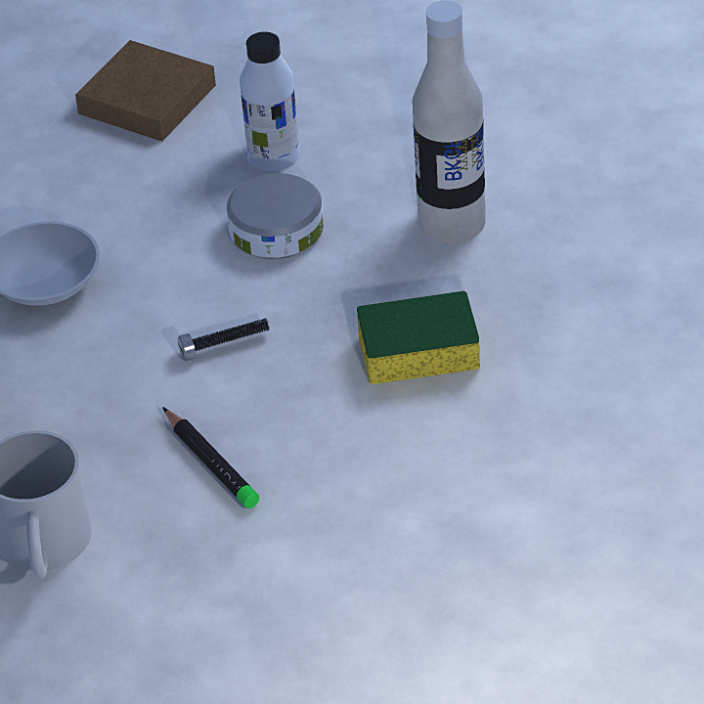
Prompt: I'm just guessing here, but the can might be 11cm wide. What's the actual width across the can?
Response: ~8cm

